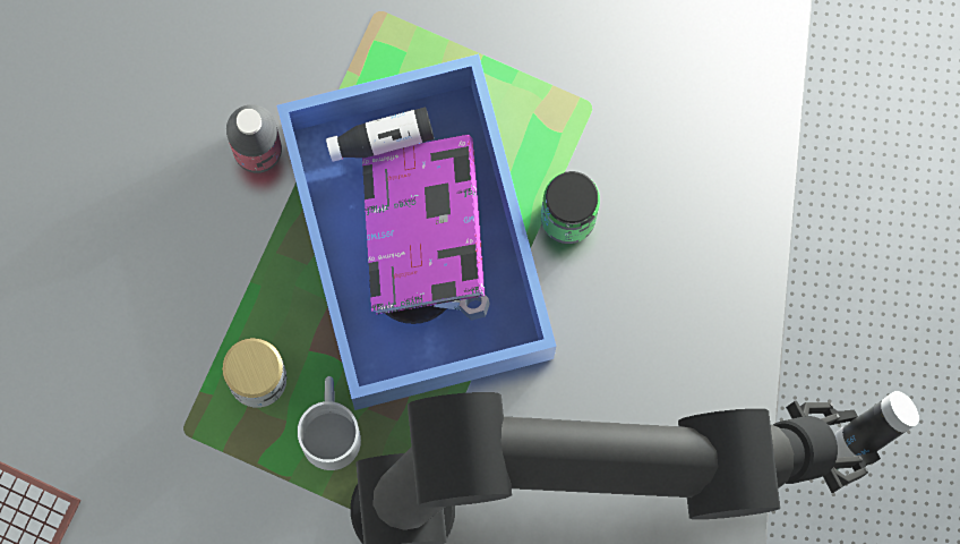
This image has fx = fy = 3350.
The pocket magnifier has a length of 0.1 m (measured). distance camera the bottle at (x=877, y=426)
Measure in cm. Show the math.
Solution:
Physical size ≈ 10.5 cm
Edge pixels: (837, 454), (911, 403)
Size in the image = √((911 - 837)² + (454 - 403)²) = 90 px
Depth = focal length · physical size / size in the image = 3350 · 10.5 / 90 = 390.8 cm
